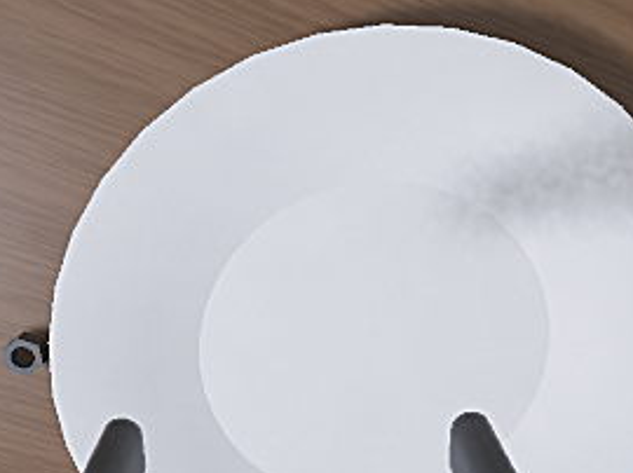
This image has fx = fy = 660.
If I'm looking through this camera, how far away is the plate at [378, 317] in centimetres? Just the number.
23.4
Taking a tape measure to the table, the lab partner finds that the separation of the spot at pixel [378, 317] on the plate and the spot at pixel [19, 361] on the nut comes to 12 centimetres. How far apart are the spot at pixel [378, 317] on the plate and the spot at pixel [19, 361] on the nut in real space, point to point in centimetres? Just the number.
12
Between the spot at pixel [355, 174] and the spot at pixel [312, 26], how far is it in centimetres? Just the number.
4.5
